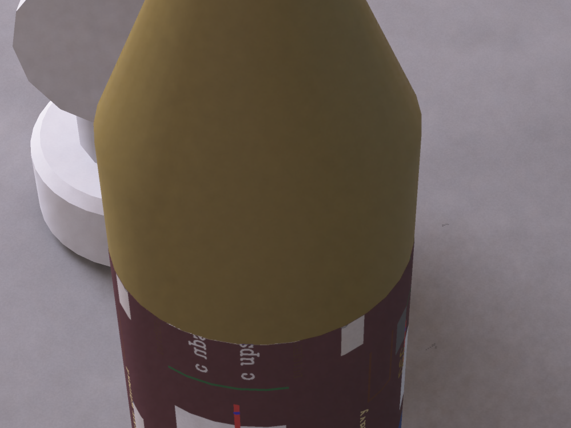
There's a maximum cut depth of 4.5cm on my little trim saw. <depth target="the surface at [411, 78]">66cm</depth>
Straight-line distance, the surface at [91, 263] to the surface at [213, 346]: 23cm.
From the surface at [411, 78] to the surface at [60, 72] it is 18.9cm.
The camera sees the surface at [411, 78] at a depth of 66cm.
